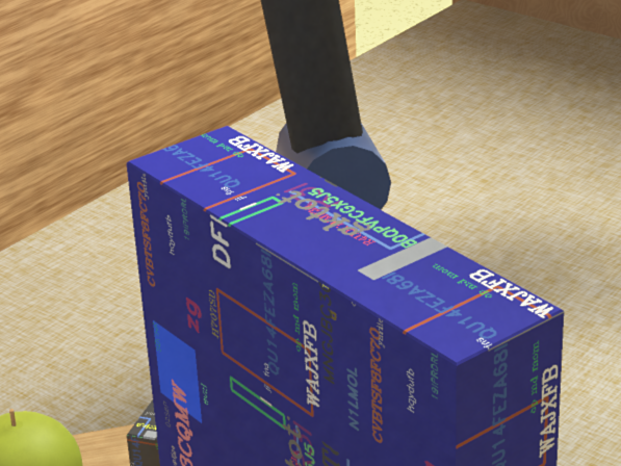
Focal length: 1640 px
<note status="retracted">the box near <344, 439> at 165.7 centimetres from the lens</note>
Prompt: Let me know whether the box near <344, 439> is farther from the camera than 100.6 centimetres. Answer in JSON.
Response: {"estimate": false}

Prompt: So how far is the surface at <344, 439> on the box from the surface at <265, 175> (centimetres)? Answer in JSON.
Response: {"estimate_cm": 12.2}

